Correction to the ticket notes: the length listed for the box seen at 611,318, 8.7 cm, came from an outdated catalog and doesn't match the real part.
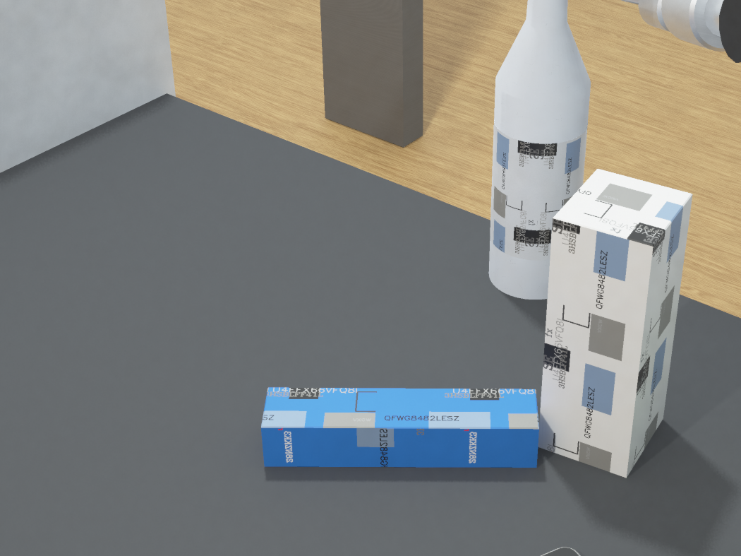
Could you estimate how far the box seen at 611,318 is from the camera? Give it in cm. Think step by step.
True size ≈ 21.1 cm
Edge pixels: (588, 464), (626, 177)
Size in the image = √((626 - 588)² + (464 - 177)²) = 290 px
Focal length ≈ 1340 px
Distance = focal length × true size / size in the image = 1340 × 21.1 / 290 = 97.5 cm
